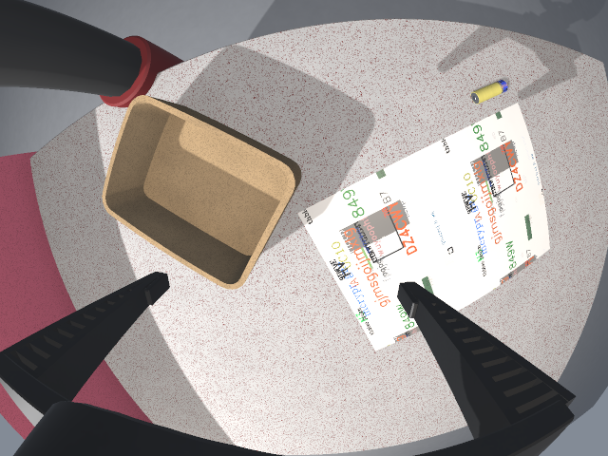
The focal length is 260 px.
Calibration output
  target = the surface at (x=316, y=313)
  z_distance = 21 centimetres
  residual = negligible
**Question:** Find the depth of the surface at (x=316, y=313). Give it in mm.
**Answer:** 210

